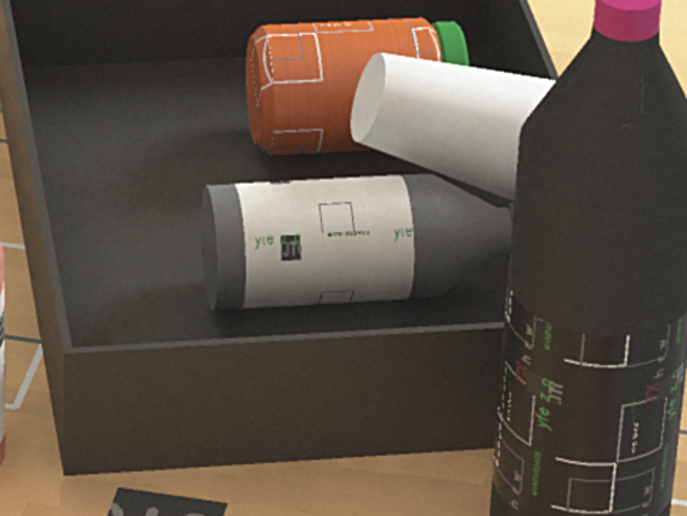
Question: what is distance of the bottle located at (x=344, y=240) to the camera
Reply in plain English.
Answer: I'd estimate 1.96 meters.

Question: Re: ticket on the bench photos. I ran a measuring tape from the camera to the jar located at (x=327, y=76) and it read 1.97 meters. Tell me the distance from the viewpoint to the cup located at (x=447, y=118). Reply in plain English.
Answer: The depth is 1.87 meters.

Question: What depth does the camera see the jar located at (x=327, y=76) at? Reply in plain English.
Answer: It's 1.97 meters away.

